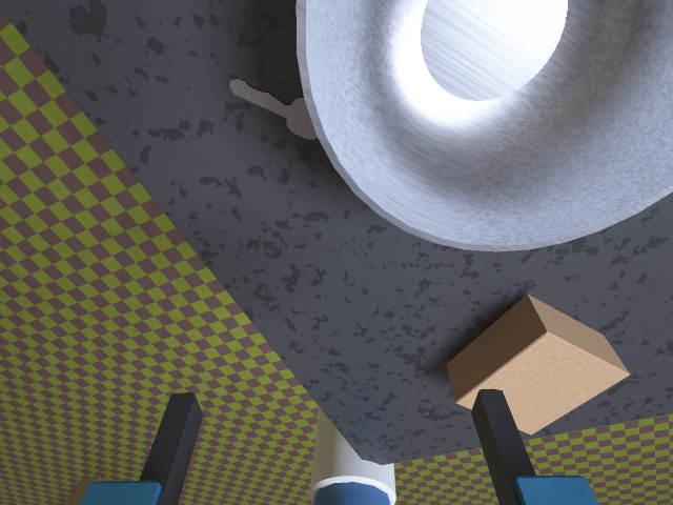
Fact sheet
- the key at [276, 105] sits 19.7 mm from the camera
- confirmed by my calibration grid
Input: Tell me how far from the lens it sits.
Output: Roughly 19.7 cm. The 19.7 mm figure must have the wrong number or unit.
